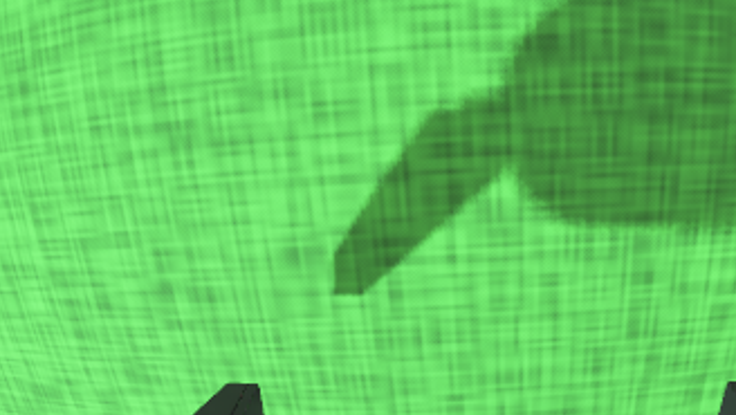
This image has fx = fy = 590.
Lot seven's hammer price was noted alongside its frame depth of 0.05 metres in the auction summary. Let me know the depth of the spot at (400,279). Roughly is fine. The depth is 0.12 metres.
